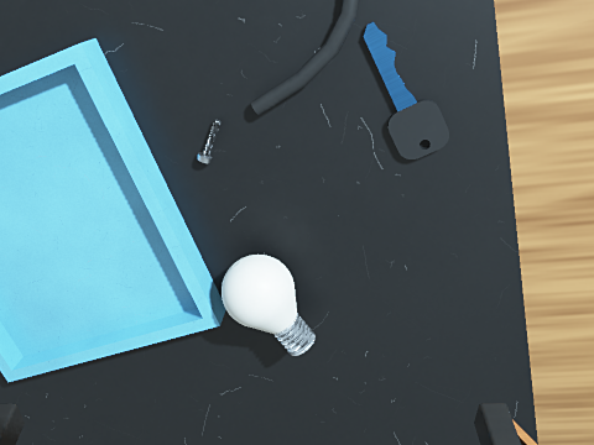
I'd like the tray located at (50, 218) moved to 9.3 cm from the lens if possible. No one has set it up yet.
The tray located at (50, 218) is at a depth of 25.1 cm.
